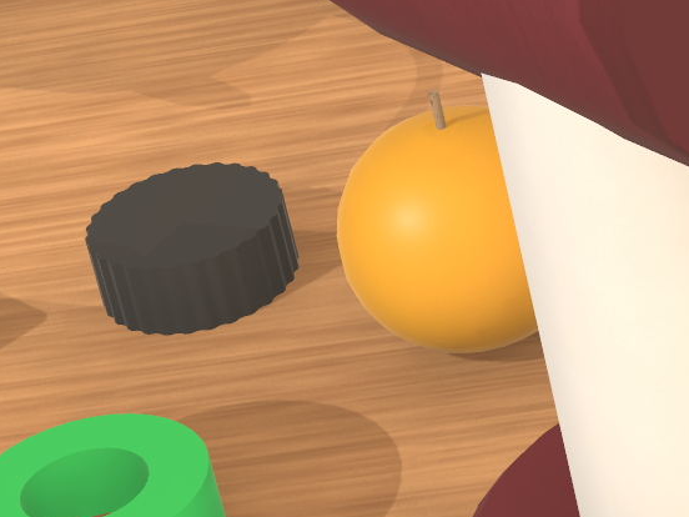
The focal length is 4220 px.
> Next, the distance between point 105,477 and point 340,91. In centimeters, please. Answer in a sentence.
Measured point to point, point 105,477 and point 340,91 are 20.6 cm apart.
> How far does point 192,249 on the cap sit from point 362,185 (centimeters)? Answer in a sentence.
Between point 192,249 on the cap and point 362,185, the distance is 7.2 cm.
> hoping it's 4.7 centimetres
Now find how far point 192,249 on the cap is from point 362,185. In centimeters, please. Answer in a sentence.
Measured point to point, point 192,249 on the cap and point 362,185 are 7.2 cm apart.
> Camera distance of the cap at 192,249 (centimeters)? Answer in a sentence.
Relative to the camera, the cap at 192,249 sits at a depth of 110.2 cm.
